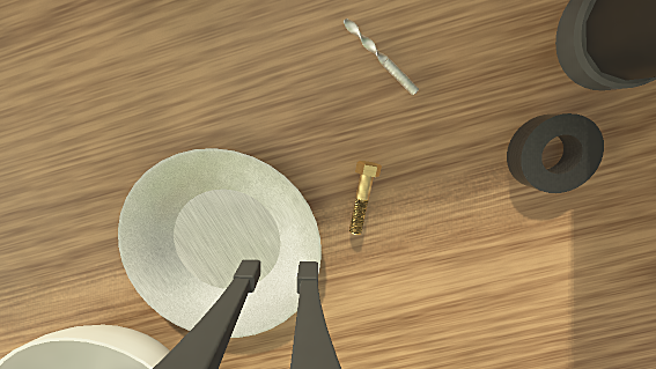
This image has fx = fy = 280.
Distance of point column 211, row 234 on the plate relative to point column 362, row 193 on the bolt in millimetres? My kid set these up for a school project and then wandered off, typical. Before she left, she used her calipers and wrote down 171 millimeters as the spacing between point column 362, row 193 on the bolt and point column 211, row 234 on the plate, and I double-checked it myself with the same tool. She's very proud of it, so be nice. It comes to 171 millimeters.
